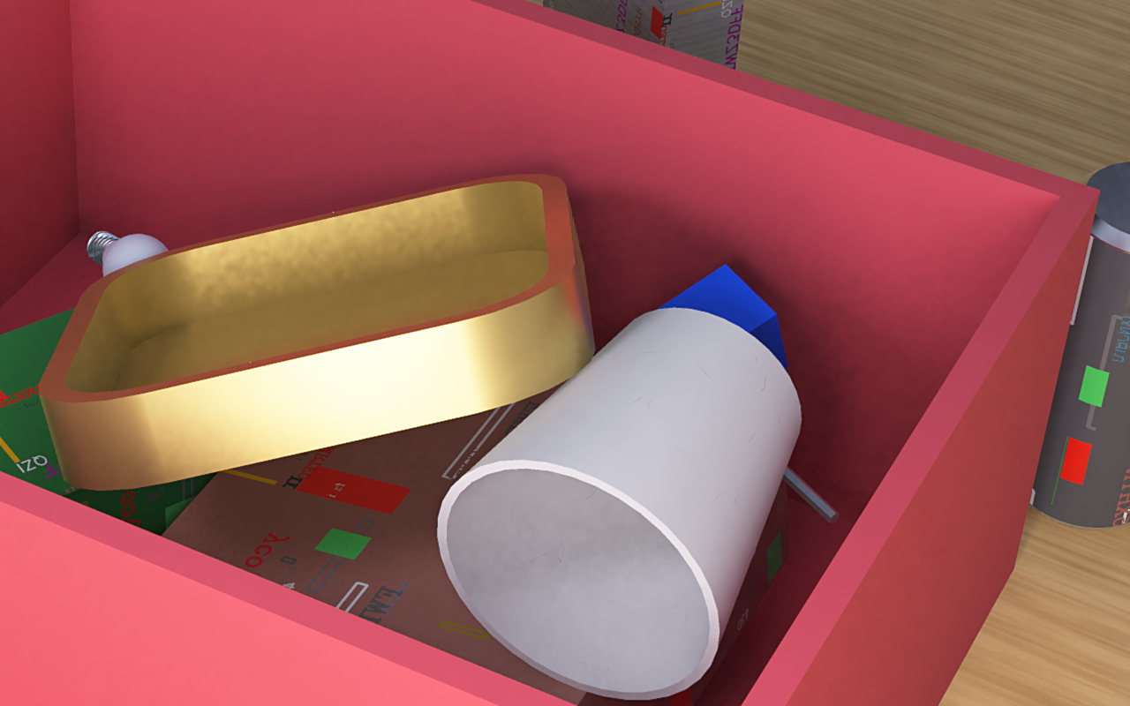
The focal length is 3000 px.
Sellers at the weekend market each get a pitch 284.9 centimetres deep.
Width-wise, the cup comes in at 8.1 centimetres.
